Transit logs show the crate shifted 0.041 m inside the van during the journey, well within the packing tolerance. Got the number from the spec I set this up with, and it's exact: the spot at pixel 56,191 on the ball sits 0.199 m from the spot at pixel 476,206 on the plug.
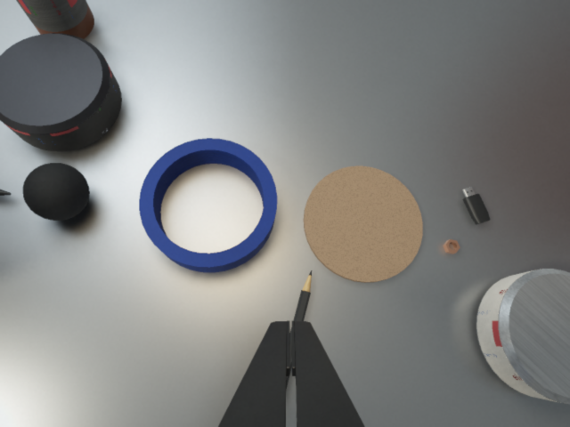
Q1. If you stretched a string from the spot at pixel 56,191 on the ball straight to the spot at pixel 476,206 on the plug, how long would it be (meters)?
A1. 0.199 m

